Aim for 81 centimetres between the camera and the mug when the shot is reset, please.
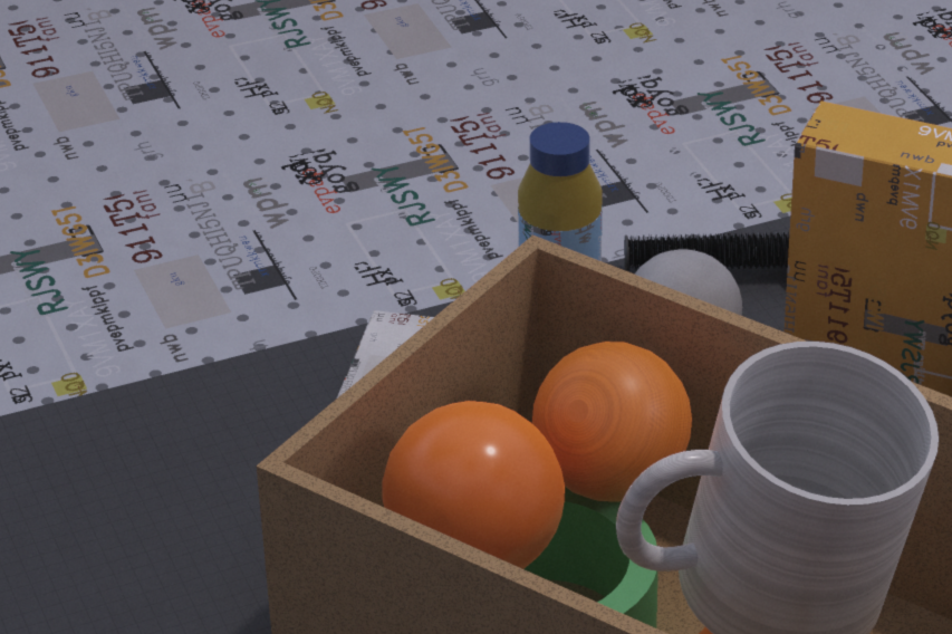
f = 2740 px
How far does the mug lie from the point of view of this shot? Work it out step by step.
Actual span ~ 12.9 cm
Endpoints: (698, 617), (910, 381)
Apparent span = sqrt((910 - 698)**2 + (617 - 381)**2) = 317 px
Depth = focal length * actual span / apparent span = 2740 * 12.9 / 317 = 111.5 cm
